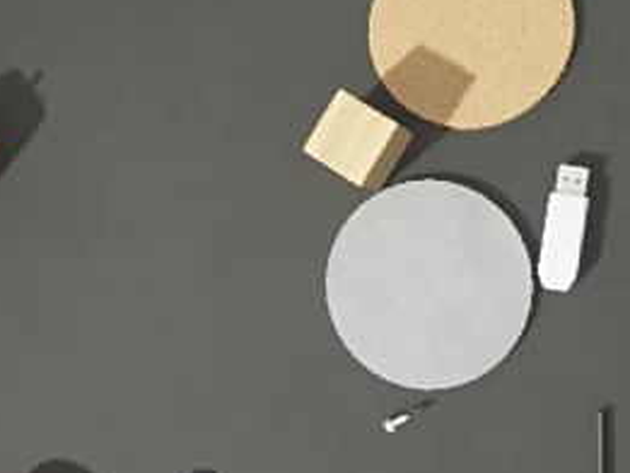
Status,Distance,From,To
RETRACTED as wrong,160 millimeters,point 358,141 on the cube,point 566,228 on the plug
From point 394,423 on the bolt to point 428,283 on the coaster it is 62 millimeters.
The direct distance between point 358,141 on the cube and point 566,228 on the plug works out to 91 millimeters.
